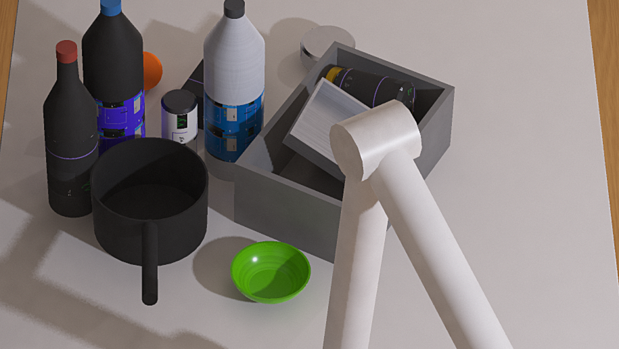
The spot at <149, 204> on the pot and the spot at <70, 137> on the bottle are 0.19 m apart.
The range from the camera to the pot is 3.88 m.
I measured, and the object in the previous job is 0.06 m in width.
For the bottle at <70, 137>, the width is 0.07 m.
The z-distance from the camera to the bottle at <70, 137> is 3.76 m.
